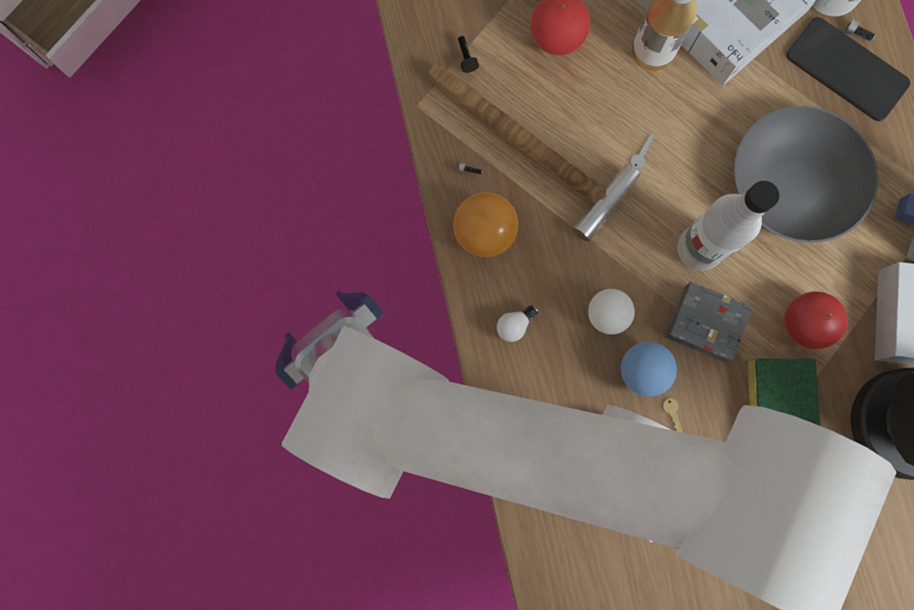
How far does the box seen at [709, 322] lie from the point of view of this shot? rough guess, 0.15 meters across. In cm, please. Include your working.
True size ~ 8.6 cm
Endpoints: (676, 308), (741, 335)
Apparent size = sqrt((741 - 676)**2 + (335 - 308)**2) = 70 px
Focal length ~ 820 px
Depth = focal length * true size / apparent size = 820 * 8.6 / 70 = 100.7 cm
